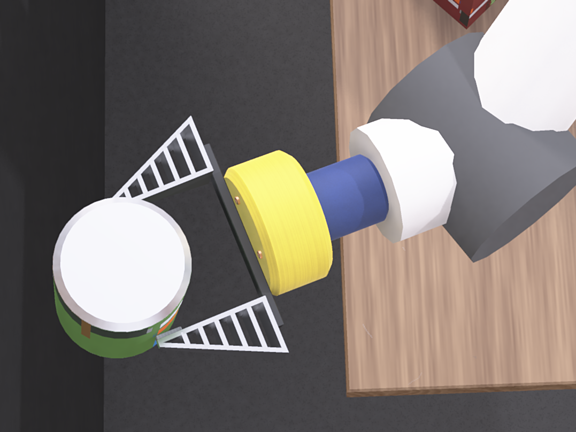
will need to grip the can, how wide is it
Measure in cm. 7 cm
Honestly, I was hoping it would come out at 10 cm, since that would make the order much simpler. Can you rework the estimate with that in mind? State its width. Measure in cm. 7 cm
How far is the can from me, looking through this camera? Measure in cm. 75 cm
